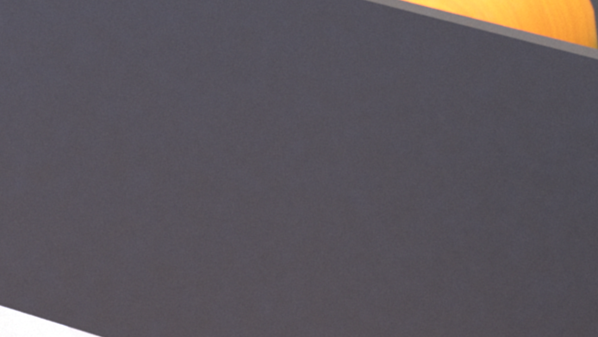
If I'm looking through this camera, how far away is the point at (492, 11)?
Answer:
46.4 centimeters, roughly.
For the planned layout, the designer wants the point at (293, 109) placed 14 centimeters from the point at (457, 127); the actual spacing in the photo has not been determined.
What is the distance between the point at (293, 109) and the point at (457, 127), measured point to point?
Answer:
3 centimeters
